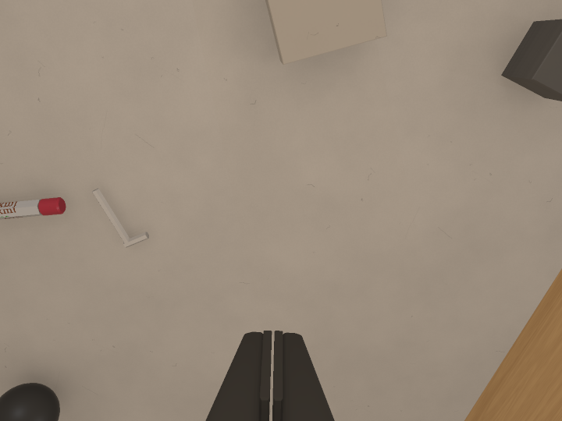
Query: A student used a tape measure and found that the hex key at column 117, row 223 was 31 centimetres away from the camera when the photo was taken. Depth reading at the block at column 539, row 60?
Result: 25.1 centimetres
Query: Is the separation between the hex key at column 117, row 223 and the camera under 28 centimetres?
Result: nope
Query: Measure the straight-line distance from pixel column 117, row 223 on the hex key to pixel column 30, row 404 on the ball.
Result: 16.3 centimetres
